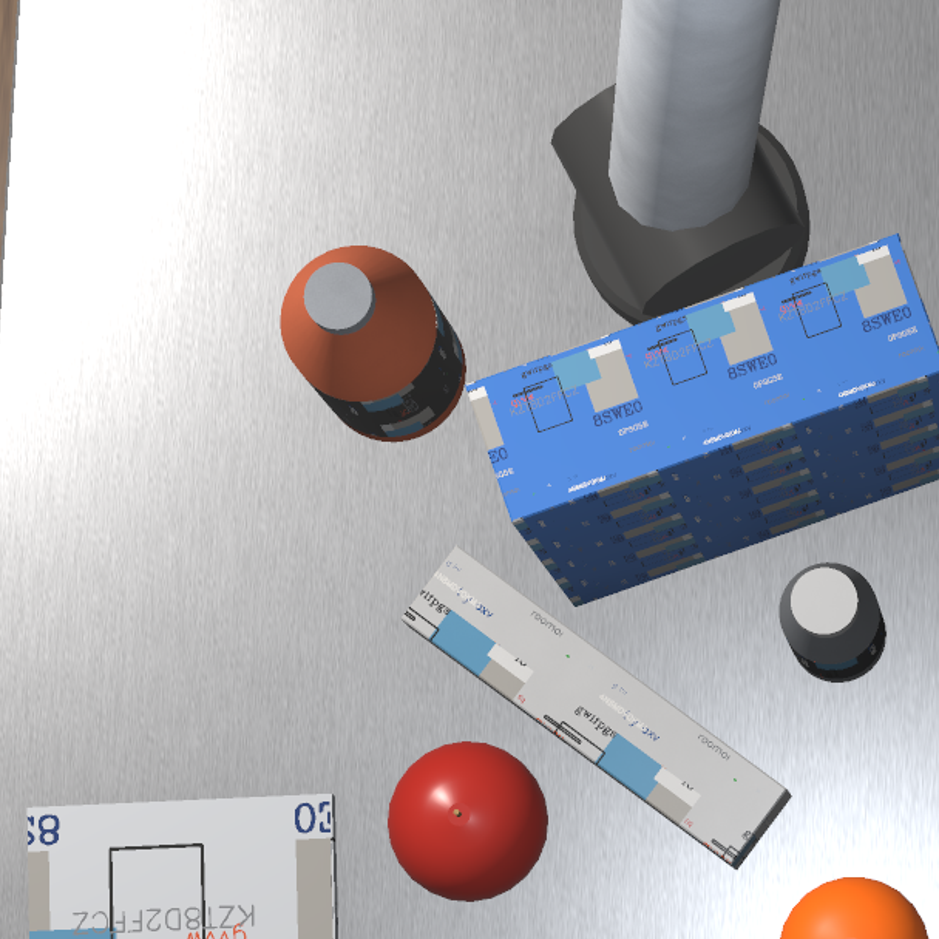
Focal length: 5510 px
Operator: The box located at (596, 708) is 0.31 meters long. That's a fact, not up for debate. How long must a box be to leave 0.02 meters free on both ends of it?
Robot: 0.35 meters.
